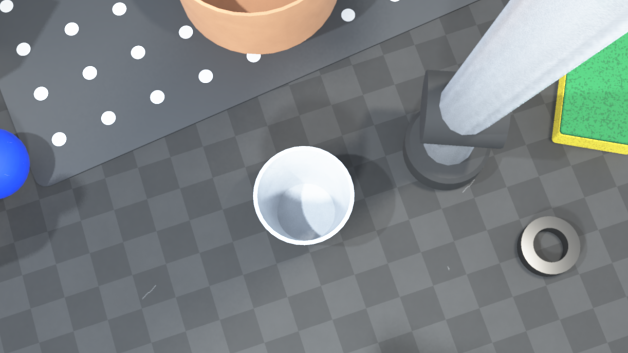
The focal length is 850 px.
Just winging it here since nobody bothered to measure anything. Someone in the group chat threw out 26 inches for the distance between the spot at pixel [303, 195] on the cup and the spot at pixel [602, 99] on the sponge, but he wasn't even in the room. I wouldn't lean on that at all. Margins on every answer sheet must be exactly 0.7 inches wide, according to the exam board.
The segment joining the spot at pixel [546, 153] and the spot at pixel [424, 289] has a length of 7 inches.
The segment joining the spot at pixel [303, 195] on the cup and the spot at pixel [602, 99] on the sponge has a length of 11.5 inches.
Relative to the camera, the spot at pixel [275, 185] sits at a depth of 30.5 inches.
